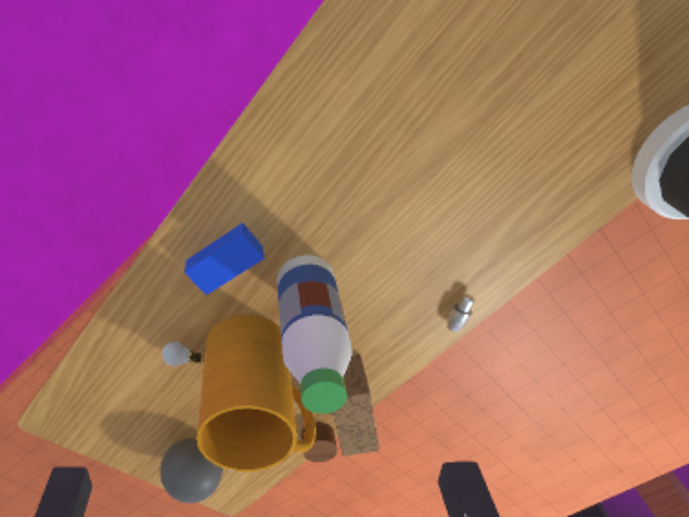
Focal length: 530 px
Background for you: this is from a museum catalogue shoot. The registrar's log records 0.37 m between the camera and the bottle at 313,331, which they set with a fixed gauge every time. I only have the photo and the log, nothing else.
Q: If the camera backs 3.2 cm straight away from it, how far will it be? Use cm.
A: 40.2 cm.
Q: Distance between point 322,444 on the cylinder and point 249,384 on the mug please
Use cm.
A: 18.4 cm.
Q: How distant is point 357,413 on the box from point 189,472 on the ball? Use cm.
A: 18 cm.
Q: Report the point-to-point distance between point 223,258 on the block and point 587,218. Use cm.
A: 29.9 cm.
